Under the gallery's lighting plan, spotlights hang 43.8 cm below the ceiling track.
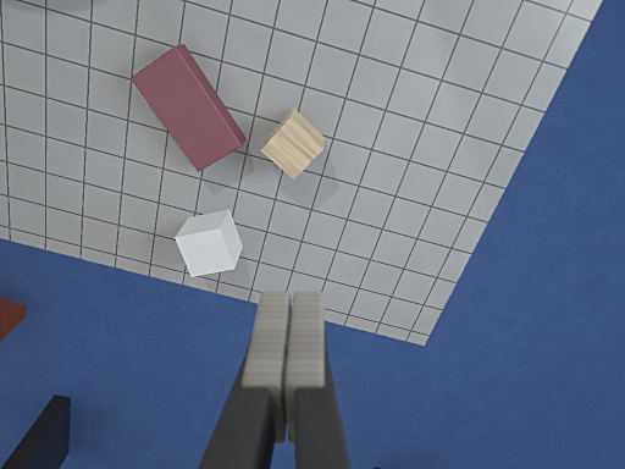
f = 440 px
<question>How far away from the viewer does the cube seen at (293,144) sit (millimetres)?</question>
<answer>314 mm</answer>
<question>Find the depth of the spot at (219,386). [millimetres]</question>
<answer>1755 mm</answer>
